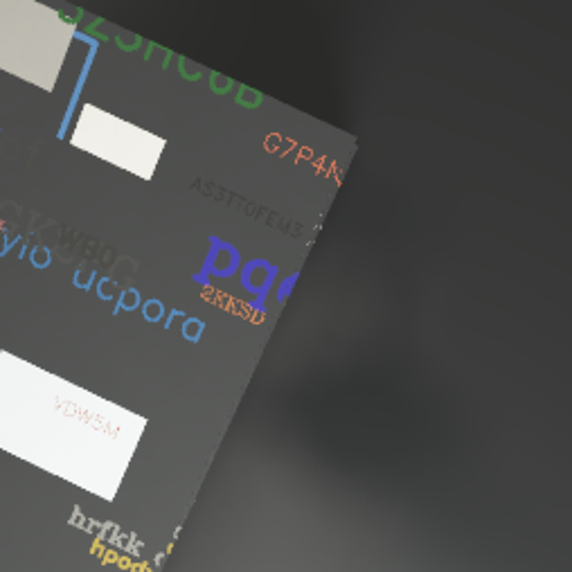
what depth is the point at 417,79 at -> Roughly 20.7cm
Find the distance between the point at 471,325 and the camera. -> Roughly 20.9cm
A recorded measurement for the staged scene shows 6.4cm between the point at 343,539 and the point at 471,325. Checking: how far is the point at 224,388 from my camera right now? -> Roughly 19.5cm
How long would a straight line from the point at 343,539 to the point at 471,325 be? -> 6.4cm
